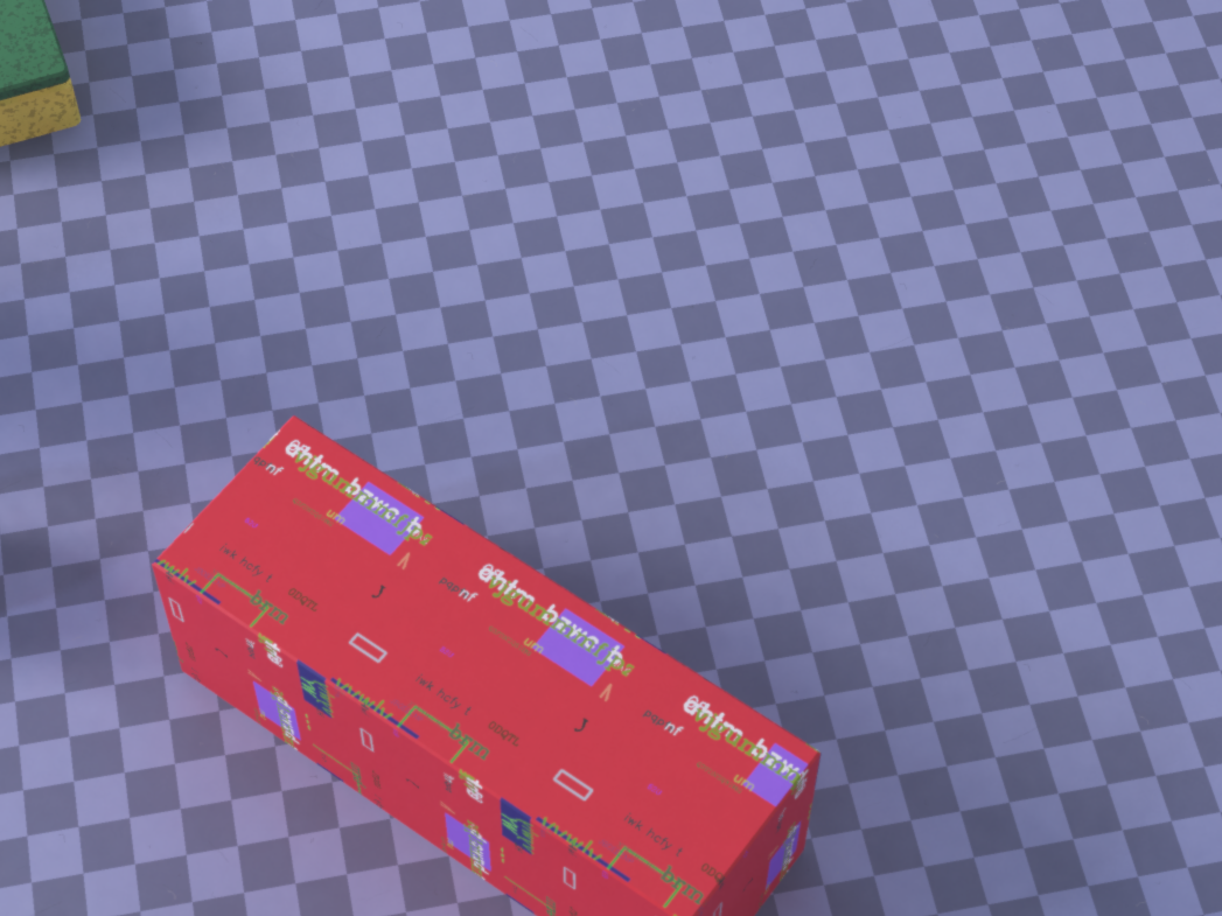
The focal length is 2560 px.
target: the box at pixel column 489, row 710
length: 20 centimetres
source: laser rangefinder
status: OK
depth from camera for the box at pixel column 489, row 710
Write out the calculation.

Real size ≈ 20.0 cm, as given
Edges: (206, 507), (768, 896)
Size in the image = √((768 − 206)² + (896 − 507)²) = 683 px
Depth = focal length × real size ÷ size in the image = 2560 × 20.0 ÷ 683 = 75.0 cm
